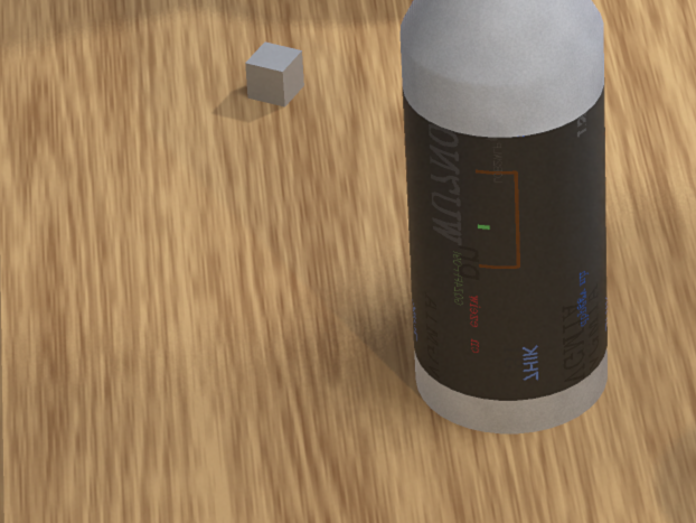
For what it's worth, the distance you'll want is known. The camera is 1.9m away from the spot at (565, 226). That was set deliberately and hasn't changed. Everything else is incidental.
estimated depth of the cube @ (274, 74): 2.2m.
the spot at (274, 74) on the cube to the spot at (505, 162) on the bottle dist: 0.35m.
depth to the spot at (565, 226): 1.9m.
